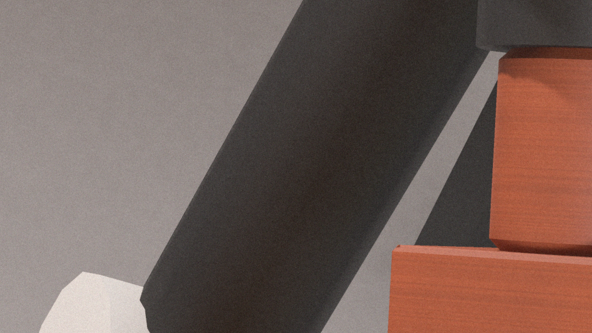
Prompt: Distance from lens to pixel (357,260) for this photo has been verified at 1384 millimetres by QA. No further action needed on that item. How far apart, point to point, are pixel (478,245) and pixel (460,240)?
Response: 40 millimetres

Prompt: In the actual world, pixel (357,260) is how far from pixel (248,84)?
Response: 4162 millimetres

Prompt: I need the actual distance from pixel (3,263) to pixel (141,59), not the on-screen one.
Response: 1142 millimetres

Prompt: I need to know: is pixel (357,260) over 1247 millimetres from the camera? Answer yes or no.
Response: yes

